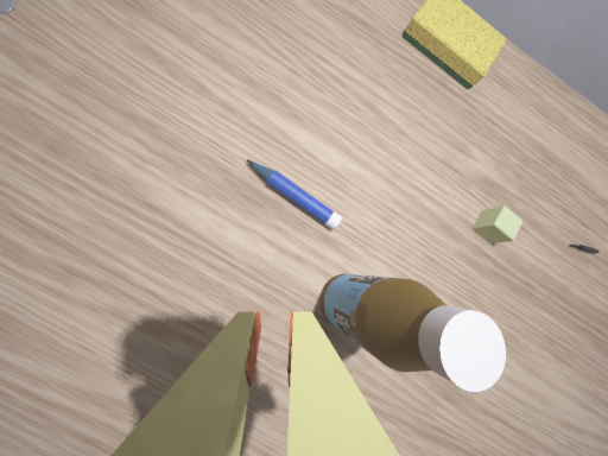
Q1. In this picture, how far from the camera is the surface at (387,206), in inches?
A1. Roughly 10.3 in.

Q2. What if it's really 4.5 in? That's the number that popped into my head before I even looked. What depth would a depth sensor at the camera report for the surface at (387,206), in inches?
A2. It's about 10.3 in away.

